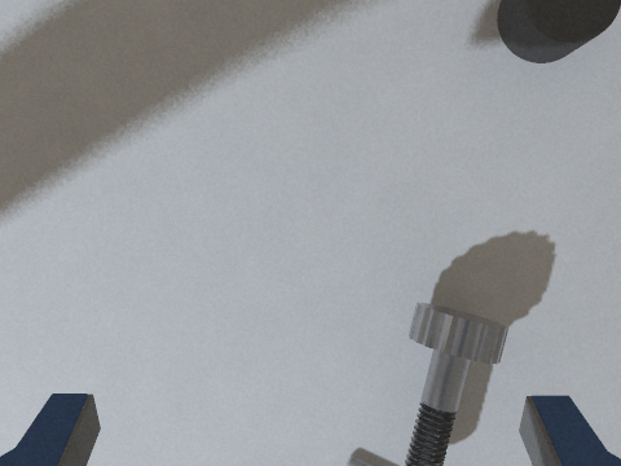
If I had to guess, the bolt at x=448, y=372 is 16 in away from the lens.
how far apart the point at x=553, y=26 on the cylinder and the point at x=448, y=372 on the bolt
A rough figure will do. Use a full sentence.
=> Between the point at x=553, y=26 on the cylinder and the point at x=448, y=372 on the bolt, the distance is 6 in.
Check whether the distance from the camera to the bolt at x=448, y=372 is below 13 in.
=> yep
